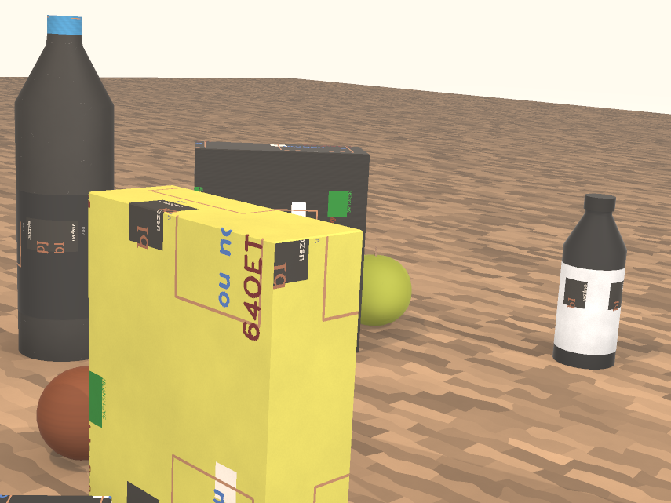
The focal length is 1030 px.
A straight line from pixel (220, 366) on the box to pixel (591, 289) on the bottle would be 54.5 cm long.
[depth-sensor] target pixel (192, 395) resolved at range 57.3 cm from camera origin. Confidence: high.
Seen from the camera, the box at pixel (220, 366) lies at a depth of 55.2 cm.
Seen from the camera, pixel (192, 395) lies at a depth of 57.3 cm.
